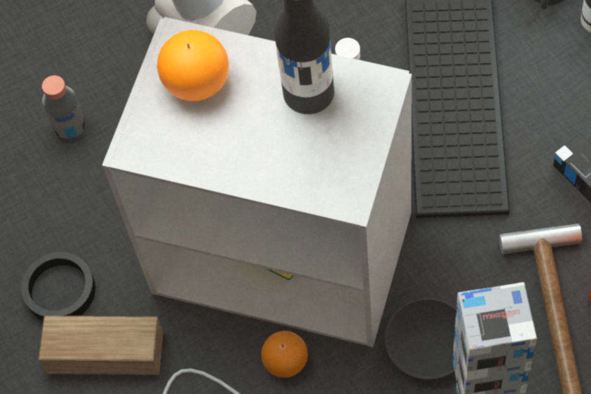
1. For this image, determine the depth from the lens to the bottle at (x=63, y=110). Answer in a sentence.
The bottle at (x=63, y=110) sits about 2.08m away.
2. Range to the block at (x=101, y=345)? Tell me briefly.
Approximately 1.96m.
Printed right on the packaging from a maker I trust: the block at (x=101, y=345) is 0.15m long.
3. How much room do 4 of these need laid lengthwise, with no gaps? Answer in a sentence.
That comes to 0.6m.
